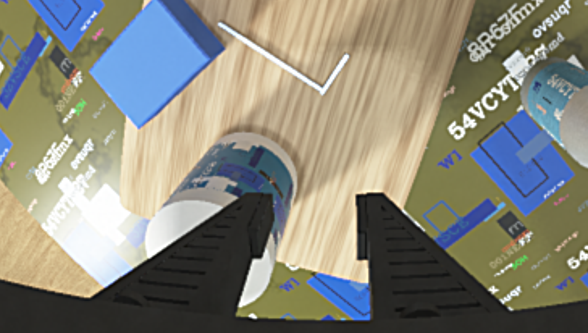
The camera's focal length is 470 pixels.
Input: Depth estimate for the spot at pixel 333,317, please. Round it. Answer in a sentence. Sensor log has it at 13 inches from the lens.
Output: It's 13 inches away.
